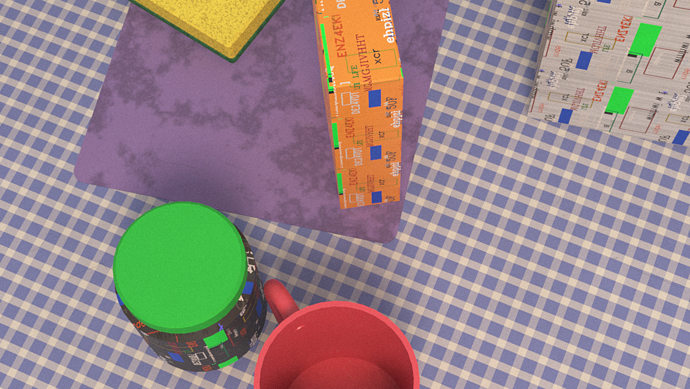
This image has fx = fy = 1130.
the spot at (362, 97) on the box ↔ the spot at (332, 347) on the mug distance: 6 inches.
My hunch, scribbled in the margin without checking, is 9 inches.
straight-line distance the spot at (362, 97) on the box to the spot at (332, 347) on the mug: 6 inches.
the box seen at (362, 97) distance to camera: 23 inches.
